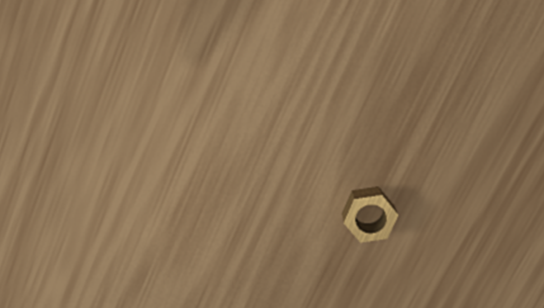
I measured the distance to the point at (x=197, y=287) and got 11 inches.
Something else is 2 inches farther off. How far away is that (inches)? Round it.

13

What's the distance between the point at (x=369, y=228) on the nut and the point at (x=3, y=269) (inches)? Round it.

6

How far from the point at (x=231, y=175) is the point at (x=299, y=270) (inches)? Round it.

2

